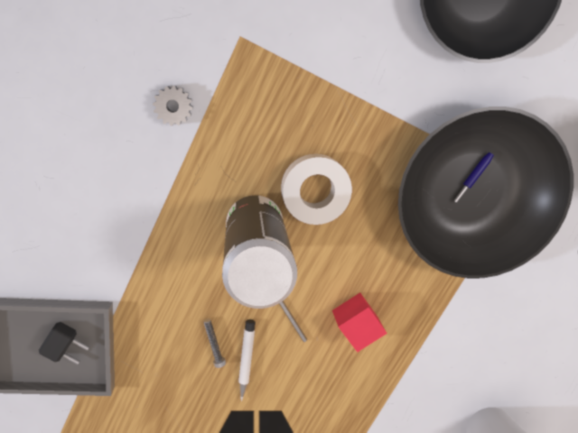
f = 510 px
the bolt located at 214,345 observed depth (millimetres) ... 506
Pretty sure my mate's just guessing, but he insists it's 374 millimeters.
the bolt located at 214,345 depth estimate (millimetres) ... 506
